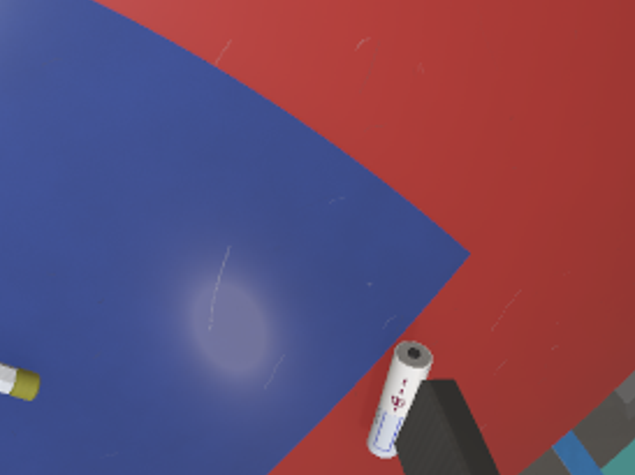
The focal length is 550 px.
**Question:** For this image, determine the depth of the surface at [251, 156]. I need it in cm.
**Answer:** About 17.3 centimetres

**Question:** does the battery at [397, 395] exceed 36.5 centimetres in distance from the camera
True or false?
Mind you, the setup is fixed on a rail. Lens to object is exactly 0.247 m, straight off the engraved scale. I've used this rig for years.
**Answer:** False

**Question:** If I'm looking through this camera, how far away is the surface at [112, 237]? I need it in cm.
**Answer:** About 16.4 centimetres

